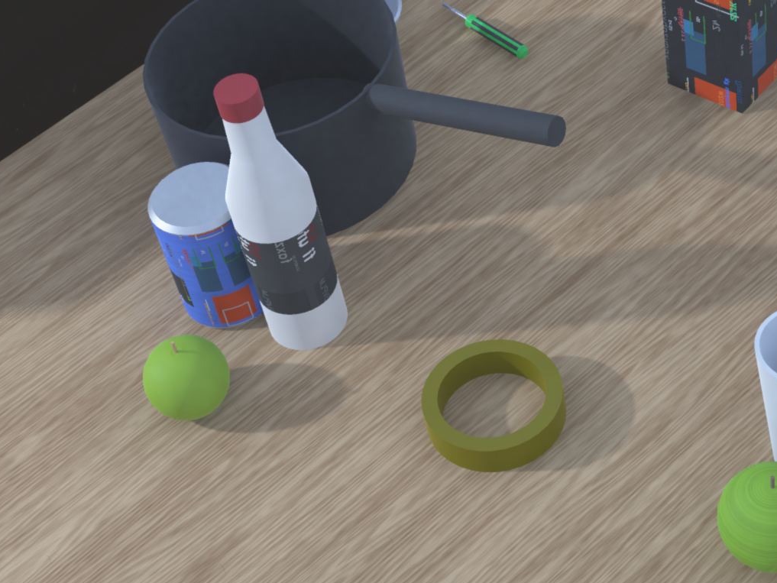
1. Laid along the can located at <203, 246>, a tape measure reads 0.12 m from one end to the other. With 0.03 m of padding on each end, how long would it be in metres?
0.18
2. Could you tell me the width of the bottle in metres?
0.06
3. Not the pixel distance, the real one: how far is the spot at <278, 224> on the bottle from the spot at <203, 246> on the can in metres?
0.08
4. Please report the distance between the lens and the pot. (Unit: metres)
1.44
